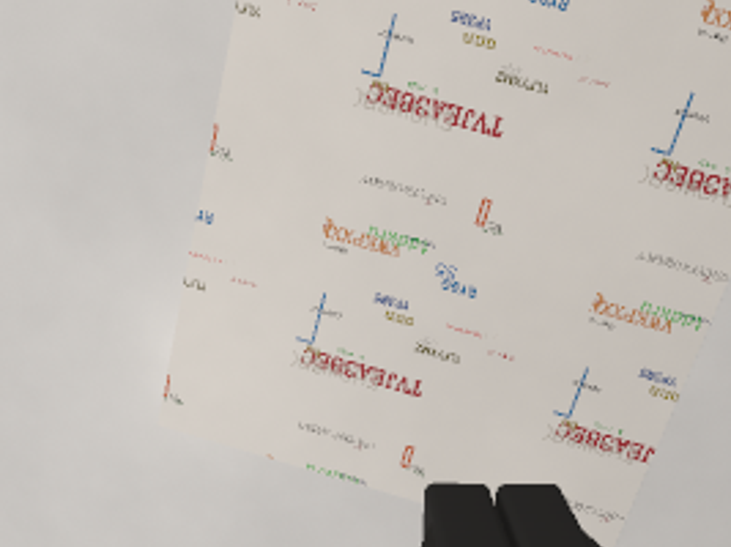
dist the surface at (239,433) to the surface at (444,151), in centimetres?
15.3 cm
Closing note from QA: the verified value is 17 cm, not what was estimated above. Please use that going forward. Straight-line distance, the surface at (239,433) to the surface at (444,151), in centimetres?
17 cm
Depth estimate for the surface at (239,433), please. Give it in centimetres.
46.9 cm
